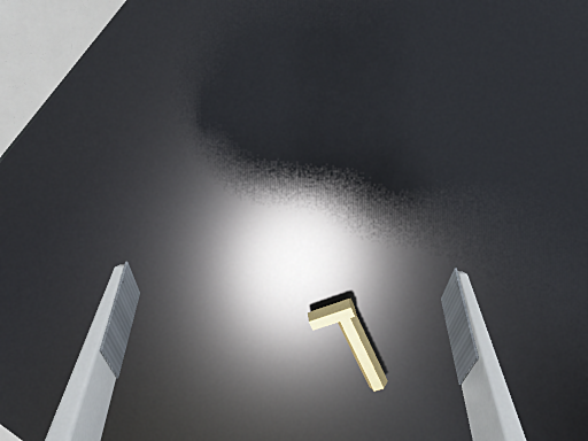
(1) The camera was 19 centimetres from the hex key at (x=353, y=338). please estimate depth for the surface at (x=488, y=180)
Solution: ~16.9 centimetres
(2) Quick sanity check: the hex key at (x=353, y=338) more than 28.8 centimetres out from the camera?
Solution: no
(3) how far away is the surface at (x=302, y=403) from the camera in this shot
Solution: ~21.4 centimetres
